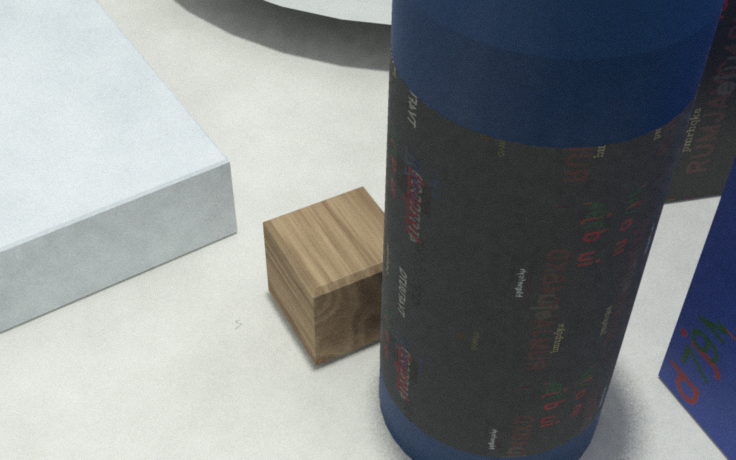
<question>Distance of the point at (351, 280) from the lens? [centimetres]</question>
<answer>25.3</answer>
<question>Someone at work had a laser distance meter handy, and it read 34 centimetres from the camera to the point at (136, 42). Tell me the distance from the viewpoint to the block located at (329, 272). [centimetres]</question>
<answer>23.1</answer>
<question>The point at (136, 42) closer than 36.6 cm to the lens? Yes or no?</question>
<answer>Yes</answer>
